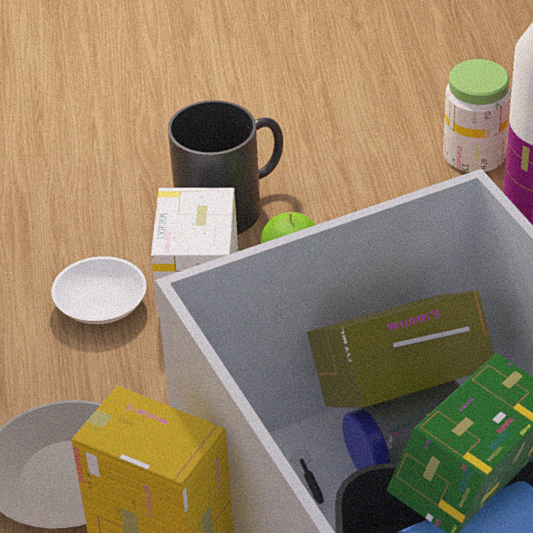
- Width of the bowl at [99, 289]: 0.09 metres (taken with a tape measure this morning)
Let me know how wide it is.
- 0.09 metres
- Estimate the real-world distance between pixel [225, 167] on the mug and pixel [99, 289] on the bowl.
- About 0.17 metres
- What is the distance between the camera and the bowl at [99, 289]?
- About 1.69 metres
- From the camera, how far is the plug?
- About 1.51 metres
